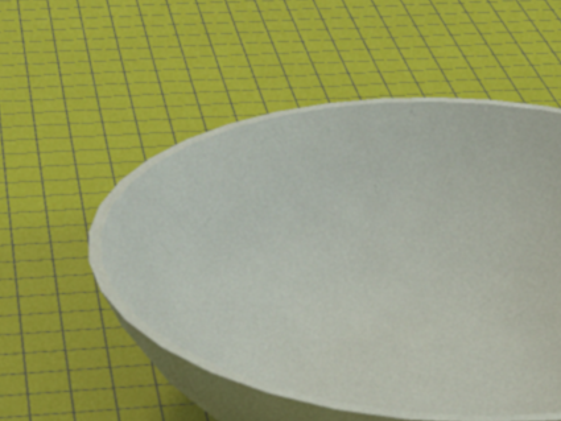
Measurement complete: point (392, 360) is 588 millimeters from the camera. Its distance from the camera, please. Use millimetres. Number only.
588
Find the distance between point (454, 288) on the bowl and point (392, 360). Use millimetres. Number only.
41
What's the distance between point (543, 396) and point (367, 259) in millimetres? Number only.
76
